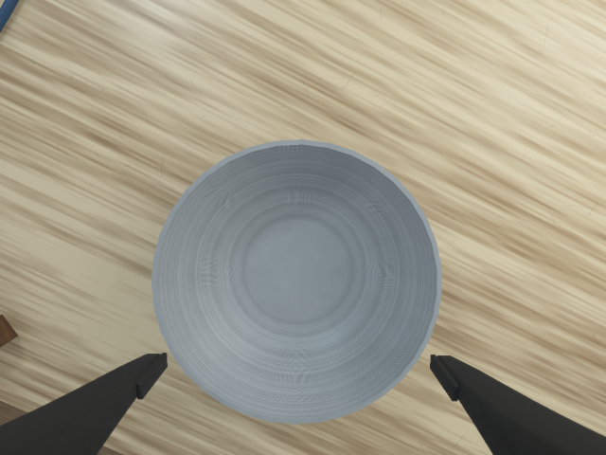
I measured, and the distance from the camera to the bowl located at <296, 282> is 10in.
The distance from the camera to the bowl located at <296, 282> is 10in.
